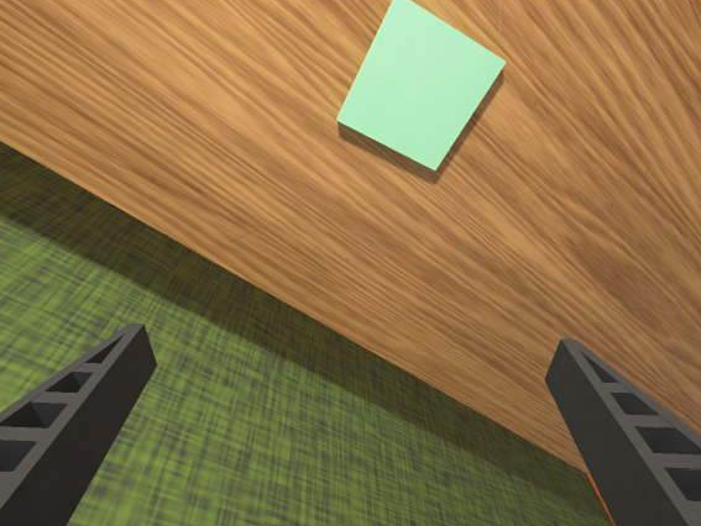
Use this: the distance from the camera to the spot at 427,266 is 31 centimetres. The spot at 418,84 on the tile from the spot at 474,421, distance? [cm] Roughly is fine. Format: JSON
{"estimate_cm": 62}

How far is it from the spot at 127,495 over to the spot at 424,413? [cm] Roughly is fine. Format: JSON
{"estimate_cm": 43}

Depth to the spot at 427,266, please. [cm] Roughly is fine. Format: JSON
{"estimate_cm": 31}

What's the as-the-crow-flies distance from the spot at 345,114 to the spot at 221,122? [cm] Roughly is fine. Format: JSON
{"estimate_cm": 8}

